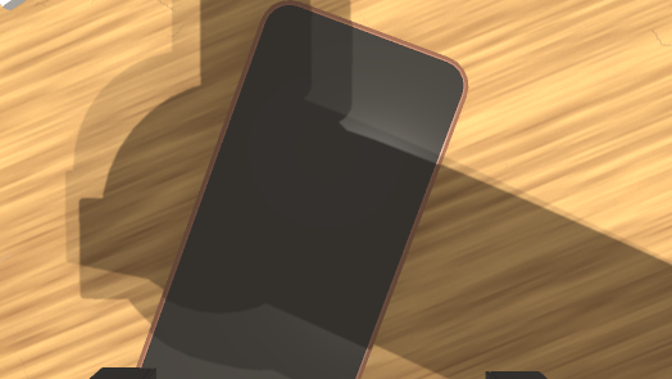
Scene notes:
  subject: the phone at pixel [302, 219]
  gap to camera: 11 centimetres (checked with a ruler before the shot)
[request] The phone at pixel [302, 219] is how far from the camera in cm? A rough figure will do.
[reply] 11
